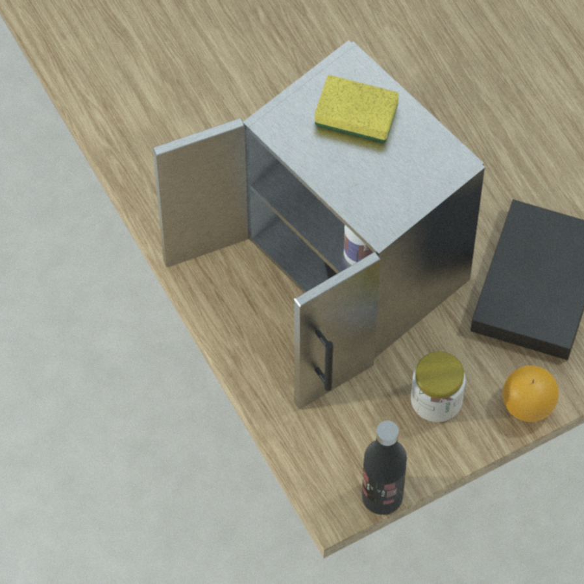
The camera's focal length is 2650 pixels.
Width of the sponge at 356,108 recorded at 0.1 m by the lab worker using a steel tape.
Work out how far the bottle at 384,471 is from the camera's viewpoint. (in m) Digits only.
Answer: 5
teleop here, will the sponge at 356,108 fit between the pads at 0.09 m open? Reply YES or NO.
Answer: NO.
